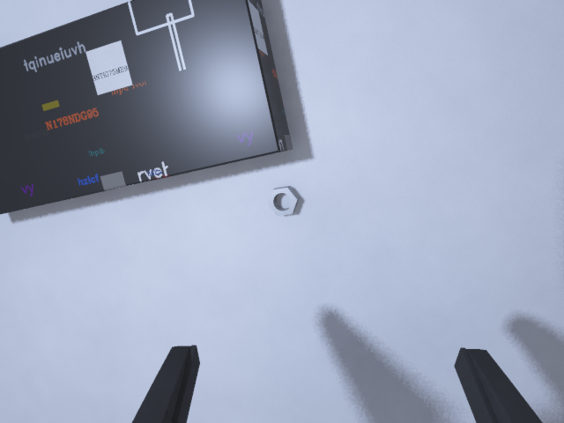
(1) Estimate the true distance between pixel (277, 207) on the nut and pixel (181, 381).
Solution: 100mm
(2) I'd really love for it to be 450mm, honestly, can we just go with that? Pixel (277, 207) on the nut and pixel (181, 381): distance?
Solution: 100mm
